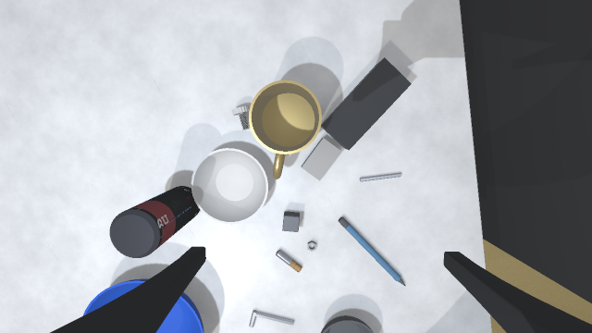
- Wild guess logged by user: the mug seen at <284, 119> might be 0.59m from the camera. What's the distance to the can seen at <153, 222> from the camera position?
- 0.296m.
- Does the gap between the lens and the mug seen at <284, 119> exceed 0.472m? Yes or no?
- No.
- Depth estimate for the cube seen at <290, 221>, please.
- 0.406m.
